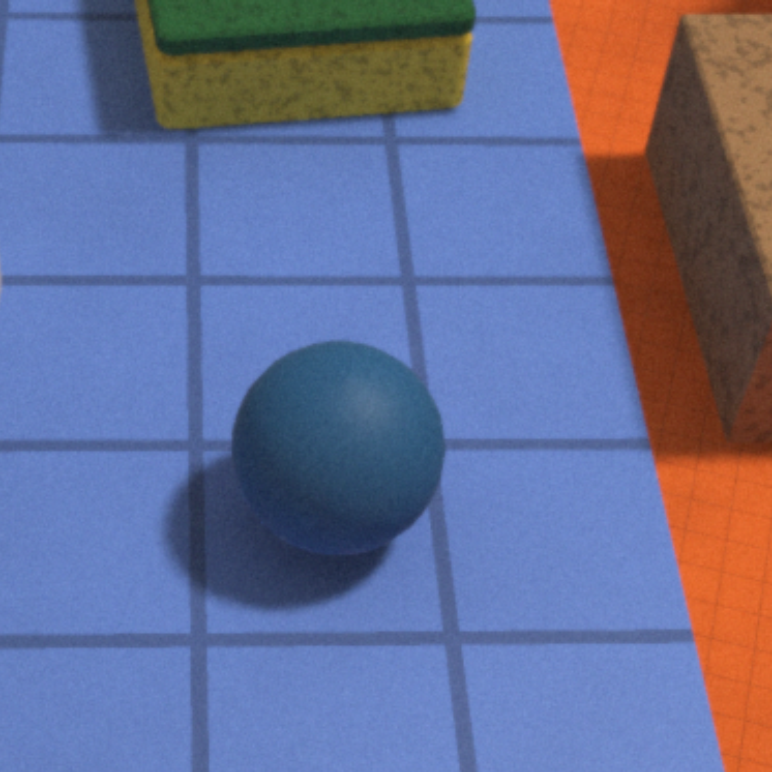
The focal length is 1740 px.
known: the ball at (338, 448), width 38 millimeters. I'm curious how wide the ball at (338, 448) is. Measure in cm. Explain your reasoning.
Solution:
Real size: about 3.8 cm, as given
No estimate is needed, so the answer is 3.8 cm.
